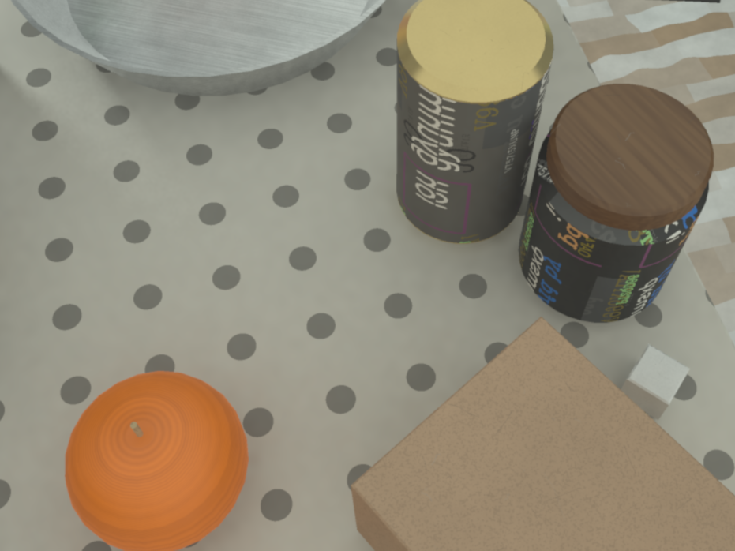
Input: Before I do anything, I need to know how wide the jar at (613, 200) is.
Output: 2.8 inches
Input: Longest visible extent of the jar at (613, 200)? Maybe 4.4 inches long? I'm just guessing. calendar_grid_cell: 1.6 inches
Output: 4.5 inches
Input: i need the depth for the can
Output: 15.1 inches
